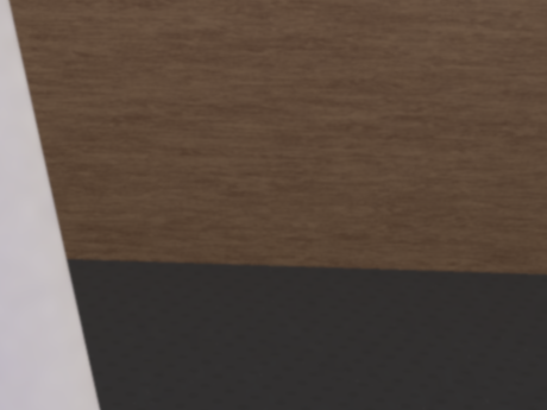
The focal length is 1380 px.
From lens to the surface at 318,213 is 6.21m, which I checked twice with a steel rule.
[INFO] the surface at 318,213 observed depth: 6.21m
